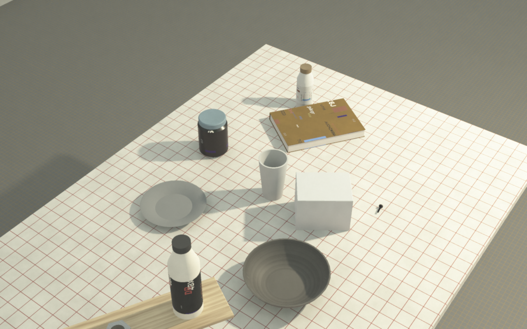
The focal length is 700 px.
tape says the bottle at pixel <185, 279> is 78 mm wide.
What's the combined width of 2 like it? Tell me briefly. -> It works out to 156 mm.
